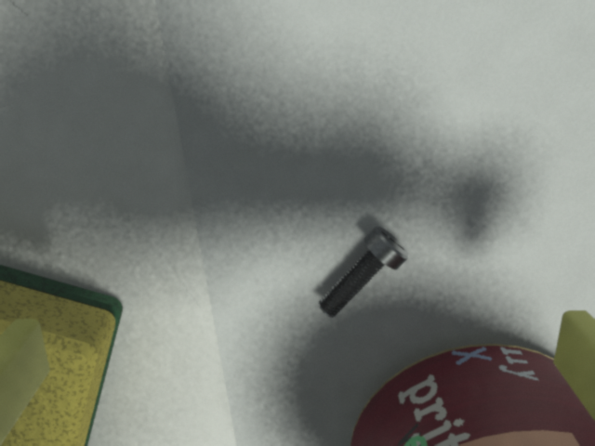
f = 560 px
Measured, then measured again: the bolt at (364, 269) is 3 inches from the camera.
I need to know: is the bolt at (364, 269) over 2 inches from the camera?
yep
